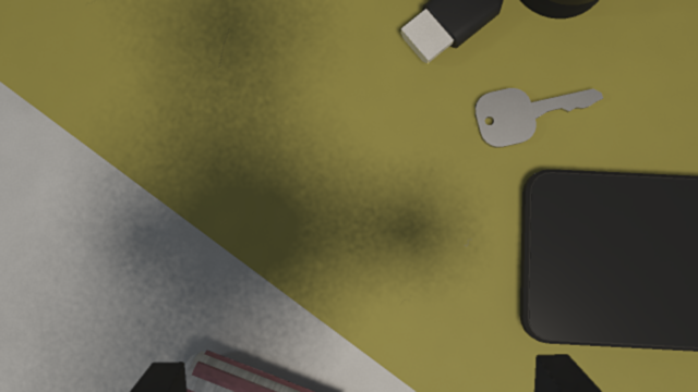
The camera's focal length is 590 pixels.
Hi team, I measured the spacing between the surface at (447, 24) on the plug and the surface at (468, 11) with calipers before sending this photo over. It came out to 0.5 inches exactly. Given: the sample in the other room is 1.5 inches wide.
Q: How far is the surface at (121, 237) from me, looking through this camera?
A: 12.1 inches from the camera.
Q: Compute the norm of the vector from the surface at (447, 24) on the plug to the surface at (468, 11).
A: 0.5 inches
